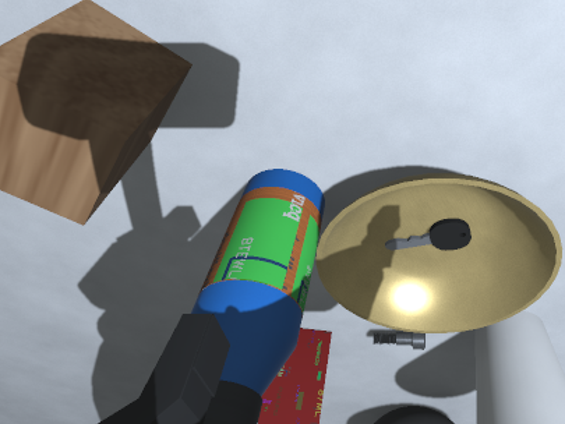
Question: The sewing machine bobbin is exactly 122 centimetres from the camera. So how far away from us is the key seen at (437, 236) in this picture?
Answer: About 23.8 centimetres.

